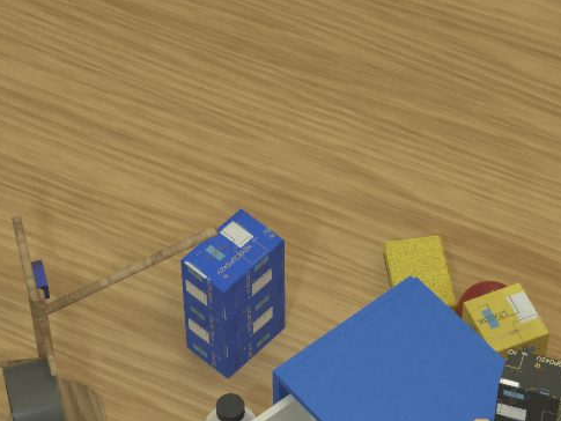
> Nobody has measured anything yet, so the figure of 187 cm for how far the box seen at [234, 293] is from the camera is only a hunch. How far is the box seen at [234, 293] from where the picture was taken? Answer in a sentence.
The depth is 235 cm.
